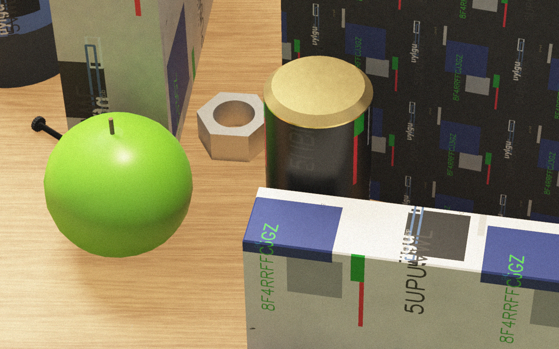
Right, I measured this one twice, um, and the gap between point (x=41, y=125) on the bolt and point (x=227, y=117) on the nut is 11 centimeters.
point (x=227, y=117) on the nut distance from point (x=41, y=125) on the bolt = 11 centimeters
